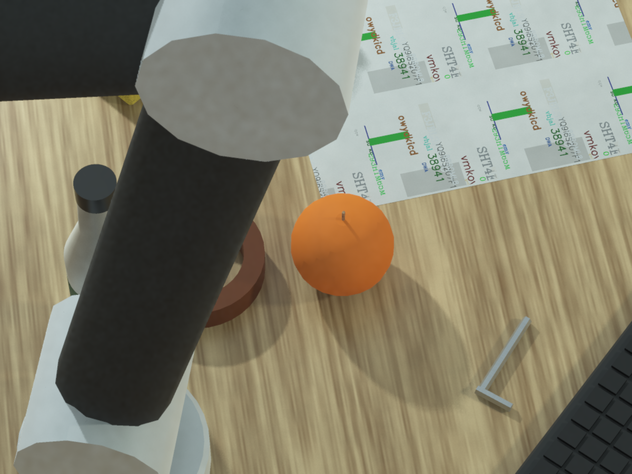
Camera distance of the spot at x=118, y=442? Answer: 1.46m
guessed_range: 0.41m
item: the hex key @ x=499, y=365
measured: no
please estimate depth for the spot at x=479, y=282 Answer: 1.71m
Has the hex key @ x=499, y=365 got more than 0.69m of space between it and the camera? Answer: yes
